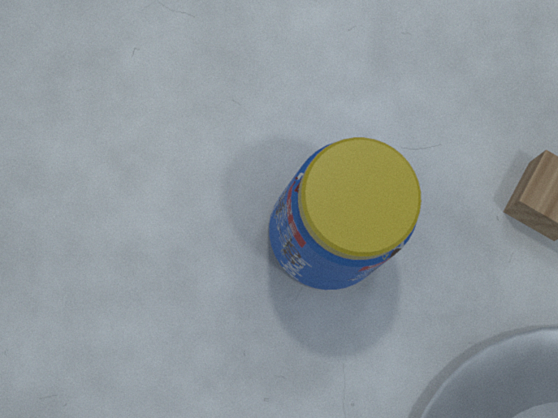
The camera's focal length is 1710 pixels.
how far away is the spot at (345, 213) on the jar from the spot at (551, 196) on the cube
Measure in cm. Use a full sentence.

The spot at (551, 196) on the cube and the spot at (345, 213) on the jar are 16cm apart.

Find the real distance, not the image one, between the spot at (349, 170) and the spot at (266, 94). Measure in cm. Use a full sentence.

The direct distance between the spot at (349, 170) and the spot at (266, 94) works out to 13.7cm.

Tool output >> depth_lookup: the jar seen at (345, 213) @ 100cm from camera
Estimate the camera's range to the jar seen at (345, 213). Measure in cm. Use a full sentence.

Measured from the camera, the jar seen at (345, 213) is 100cm away.

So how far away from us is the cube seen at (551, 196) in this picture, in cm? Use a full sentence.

The distance between the lens and the cube seen at (551, 196) is 111cm.

